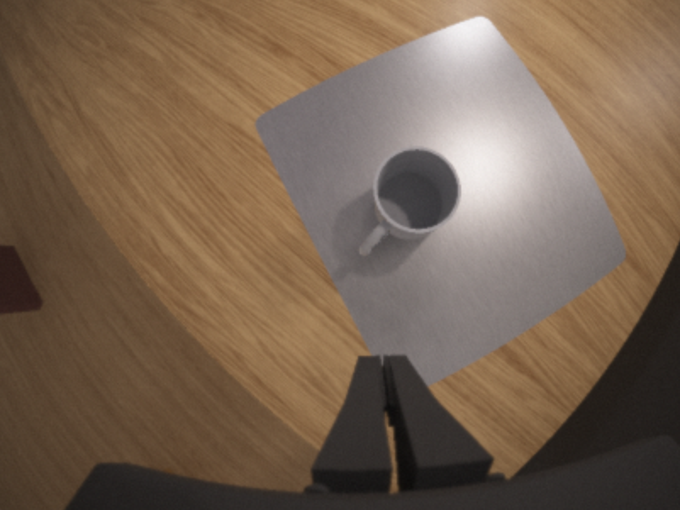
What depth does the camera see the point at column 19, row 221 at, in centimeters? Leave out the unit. 153.8
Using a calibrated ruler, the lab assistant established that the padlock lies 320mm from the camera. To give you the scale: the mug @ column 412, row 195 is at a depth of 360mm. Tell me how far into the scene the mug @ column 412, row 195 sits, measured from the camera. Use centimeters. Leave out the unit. 36
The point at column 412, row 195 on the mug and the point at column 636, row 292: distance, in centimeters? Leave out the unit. 32.1
